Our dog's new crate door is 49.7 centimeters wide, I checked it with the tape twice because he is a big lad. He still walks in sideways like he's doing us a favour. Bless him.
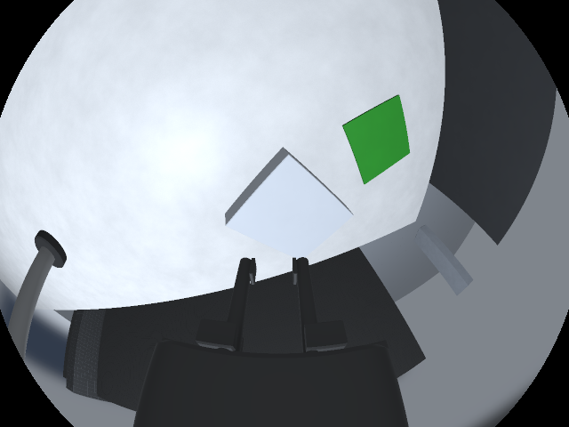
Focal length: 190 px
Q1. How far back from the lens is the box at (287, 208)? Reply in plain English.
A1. The z-distance from the camera to the box at (287, 208) is 21.9 centimeters.

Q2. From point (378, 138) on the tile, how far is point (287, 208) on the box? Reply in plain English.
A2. A string stretched from point (378, 138) on the tile to point (287, 208) on the box would measure 15.5 centimeters.

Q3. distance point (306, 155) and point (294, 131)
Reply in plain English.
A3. The straight-line distance between point (306, 155) and point (294, 131) is 3.3 centimeters.

